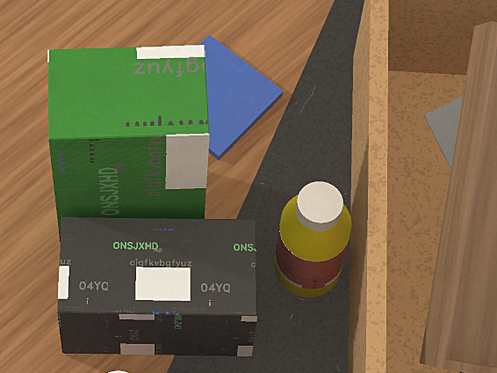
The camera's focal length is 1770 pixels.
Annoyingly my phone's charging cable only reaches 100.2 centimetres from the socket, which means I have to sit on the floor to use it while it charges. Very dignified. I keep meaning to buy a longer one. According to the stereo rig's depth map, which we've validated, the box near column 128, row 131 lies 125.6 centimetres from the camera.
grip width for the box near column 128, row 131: 11.4 centimetres
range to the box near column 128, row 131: 125.6 centimetres
